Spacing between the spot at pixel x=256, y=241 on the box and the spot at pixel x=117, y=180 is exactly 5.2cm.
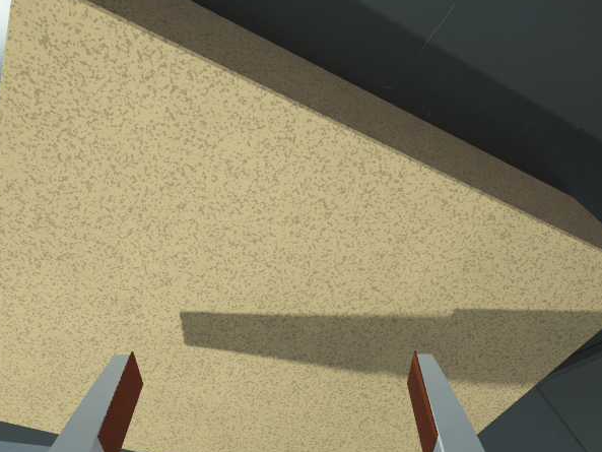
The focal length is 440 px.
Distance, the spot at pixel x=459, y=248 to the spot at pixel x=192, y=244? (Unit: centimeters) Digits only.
10.1
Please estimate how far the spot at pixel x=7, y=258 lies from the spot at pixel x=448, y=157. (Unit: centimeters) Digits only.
17.1
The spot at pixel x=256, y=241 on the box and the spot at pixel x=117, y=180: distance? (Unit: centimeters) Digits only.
5.2
